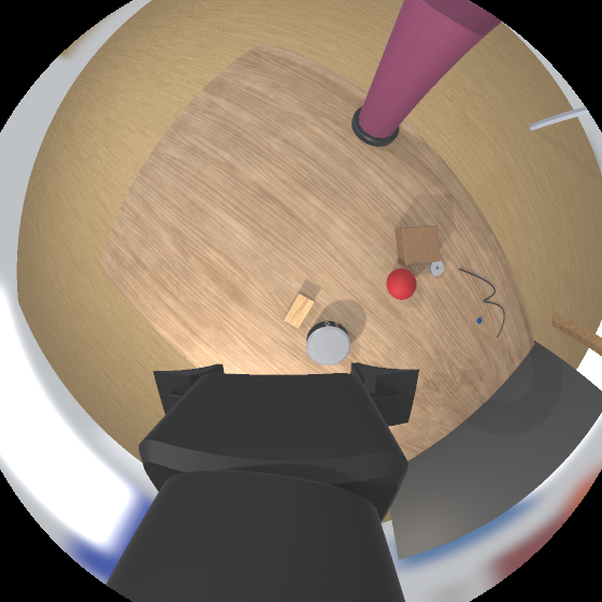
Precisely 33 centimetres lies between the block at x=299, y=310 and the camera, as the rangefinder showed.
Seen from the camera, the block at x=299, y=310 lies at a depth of 33 centimetres.
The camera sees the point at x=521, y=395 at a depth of 30.2 centimetres.
